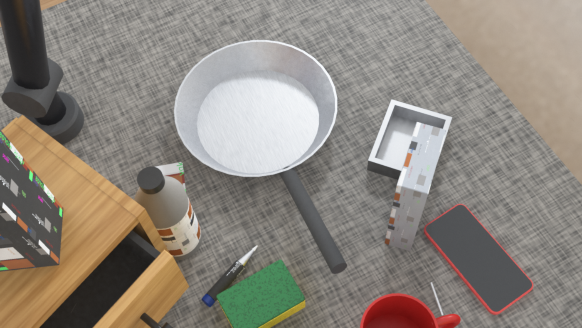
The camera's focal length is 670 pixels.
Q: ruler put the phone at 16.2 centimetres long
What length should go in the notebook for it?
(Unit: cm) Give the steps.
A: Real span: about 16.2 cm, as given
Answer: 16.2 cm
